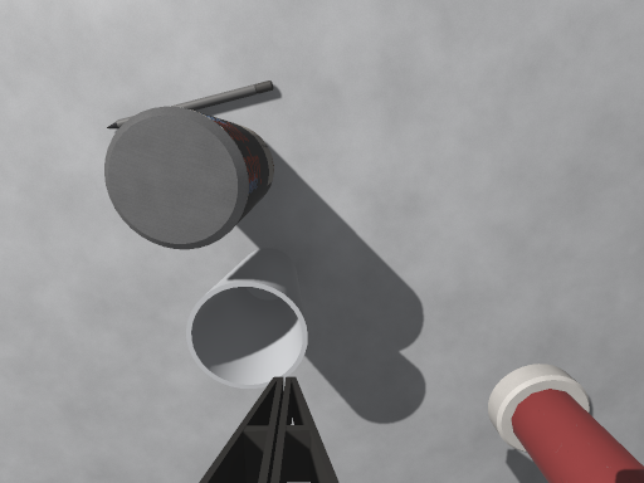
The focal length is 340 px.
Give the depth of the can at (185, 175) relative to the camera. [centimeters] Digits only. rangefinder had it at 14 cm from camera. 14
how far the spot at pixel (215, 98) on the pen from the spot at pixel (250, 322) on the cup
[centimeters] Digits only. 16
